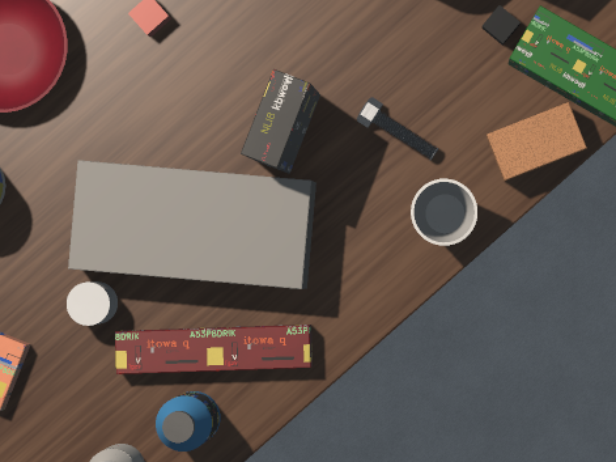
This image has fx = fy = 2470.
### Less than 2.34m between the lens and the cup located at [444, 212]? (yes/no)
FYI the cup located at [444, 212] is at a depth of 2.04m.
Yes.

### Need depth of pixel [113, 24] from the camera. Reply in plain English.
That's 2.06m.

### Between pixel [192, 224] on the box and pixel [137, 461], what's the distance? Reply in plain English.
Straight line: 0.2m.

